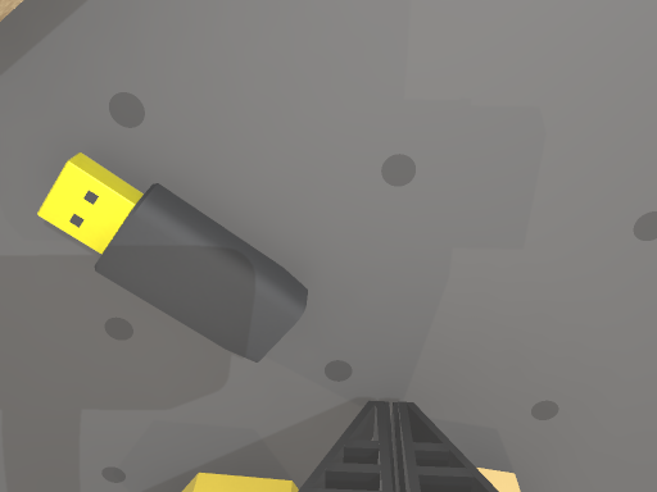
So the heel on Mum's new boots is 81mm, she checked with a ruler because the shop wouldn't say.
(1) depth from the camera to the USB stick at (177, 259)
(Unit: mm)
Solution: 87mm
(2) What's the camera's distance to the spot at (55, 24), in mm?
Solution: 80mm
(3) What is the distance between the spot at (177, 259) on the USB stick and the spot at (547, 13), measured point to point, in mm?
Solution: 67mm
